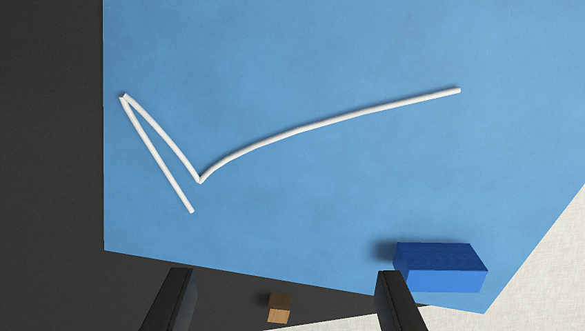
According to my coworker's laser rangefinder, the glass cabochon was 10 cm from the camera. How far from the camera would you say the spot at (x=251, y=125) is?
approximately 37.9 cm

